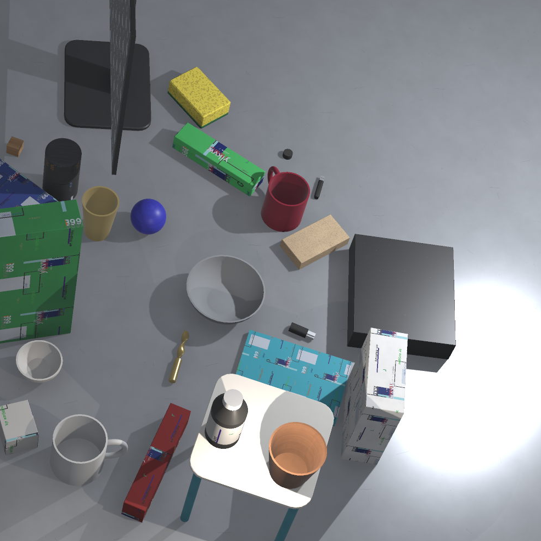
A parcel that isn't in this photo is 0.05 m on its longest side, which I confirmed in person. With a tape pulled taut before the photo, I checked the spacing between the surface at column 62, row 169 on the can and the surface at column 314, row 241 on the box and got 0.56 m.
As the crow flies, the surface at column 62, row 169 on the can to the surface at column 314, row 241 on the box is 0.56 m.
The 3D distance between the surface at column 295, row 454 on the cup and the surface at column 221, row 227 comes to 0.7 m.
